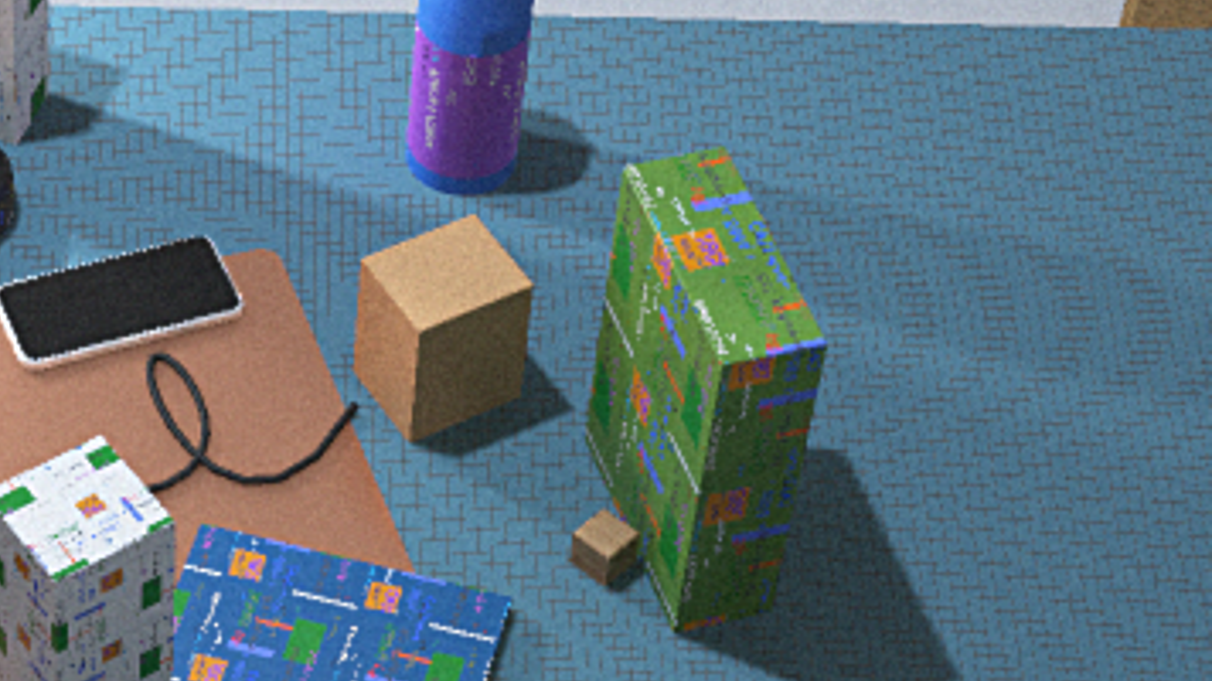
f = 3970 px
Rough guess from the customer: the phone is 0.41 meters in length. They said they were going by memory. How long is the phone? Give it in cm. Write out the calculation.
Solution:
Distance from the camera ≈ 239.4 cm
Edges: (8, 330), (226, 274)
Size in the image = √((226 − 8)² + (330 − 274)²) = 225 px
Actual size = distance from the camera × size in the image ÷ focal length = 239.4 × 225 ÷ 3970 = 13.6 cm
